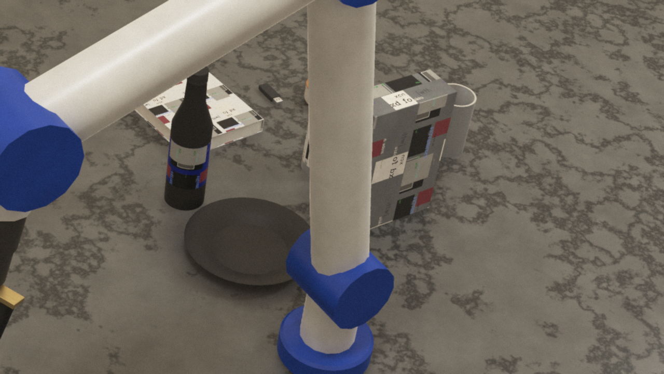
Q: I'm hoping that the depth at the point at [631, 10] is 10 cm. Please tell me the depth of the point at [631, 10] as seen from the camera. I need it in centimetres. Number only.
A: 278
